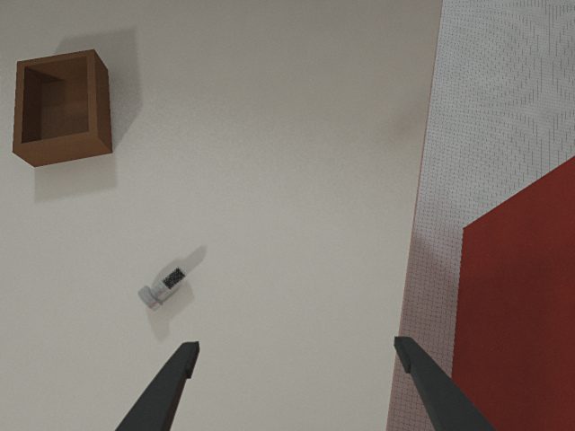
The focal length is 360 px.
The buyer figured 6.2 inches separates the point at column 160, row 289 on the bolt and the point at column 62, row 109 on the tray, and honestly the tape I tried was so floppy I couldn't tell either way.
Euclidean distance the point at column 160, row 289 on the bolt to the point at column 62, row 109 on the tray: 7.7 inches
